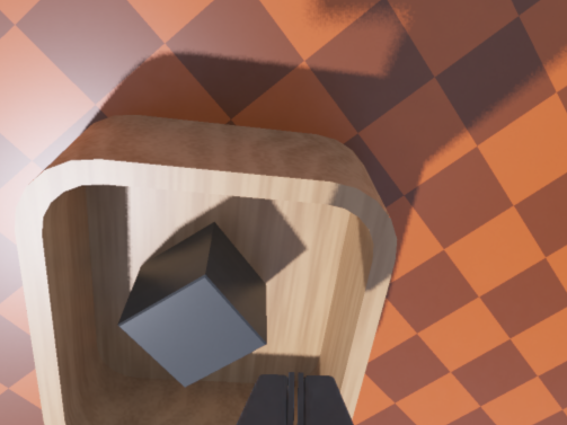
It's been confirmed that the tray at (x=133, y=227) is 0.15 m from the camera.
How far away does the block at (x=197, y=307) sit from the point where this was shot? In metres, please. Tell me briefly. The depth is 0.129 m.
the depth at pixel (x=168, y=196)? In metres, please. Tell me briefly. 0.146 m from the camera.
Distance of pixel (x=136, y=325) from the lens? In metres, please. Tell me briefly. It's 0.131 m away.
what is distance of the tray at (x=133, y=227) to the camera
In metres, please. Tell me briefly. The camera is 0.15 m from the tray at (x=133, y=227).
